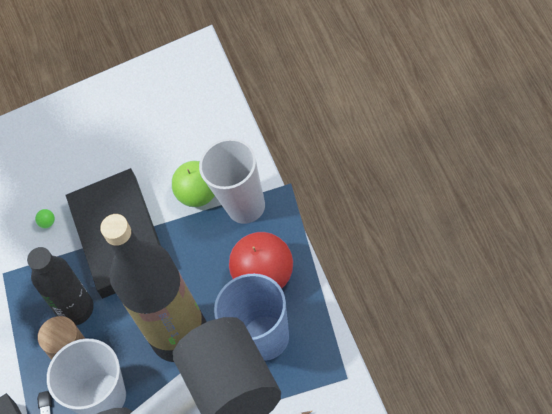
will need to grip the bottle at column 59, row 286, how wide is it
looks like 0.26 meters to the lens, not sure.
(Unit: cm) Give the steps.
Distance ≈ 198.2 cm
Edge pixels: (42, 297), (74, 274)
Apparent size = √((74 − 42)² + (297 − 274)²) = 39 px
Focal length ≈ 1610 px
Actual size = distance × apparent size ÷ focal length = 198.2 × 39 ÷ 1610 = 4.8 cm
